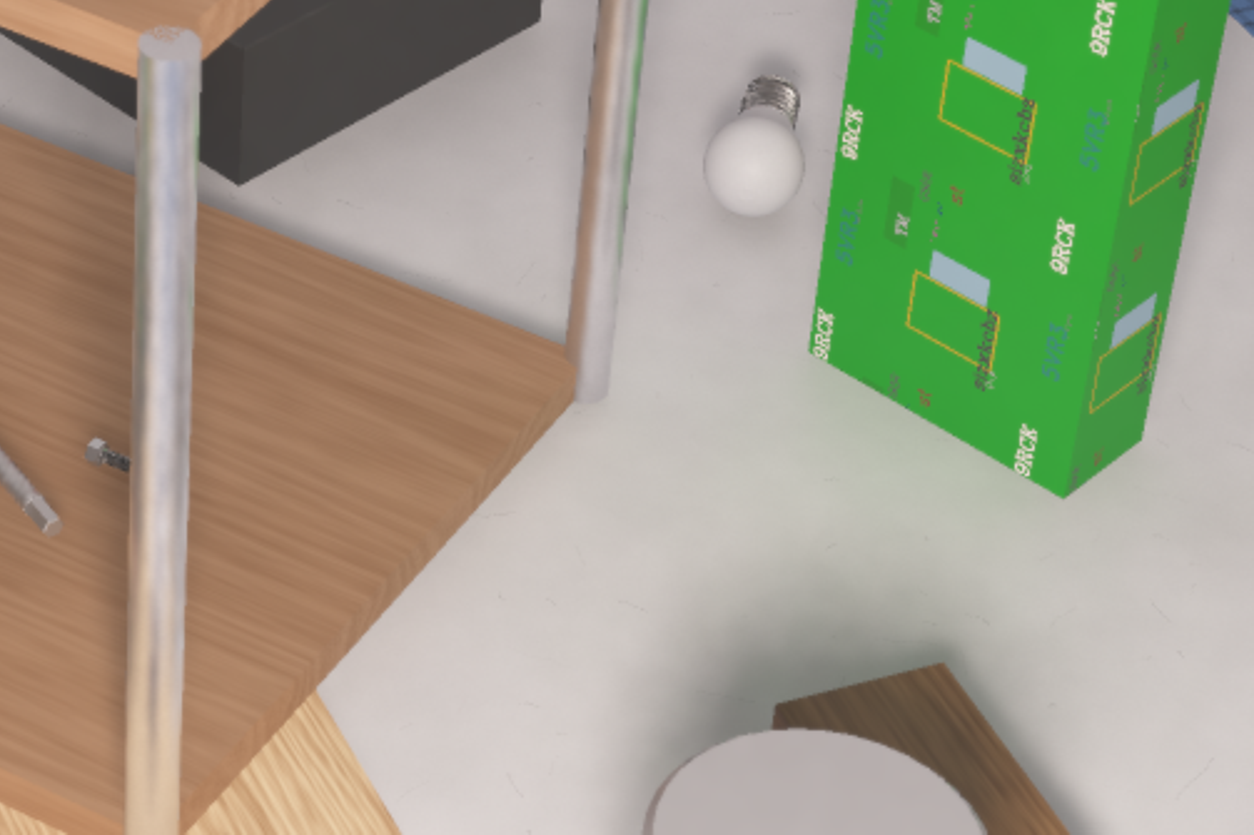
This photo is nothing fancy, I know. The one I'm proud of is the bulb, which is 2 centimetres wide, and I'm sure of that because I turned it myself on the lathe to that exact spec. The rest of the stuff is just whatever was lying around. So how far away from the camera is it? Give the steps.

Actual span ~ 2.0 cm (your figure)
Endpoints: (709, 145), (799, 145)
Span in the image = 799 - 709 = 90 px
Focal length ~ 4320 px
Depth = focal length * actual span / span in the image = 4320 * 2.0 / 90 = 96.0 cm
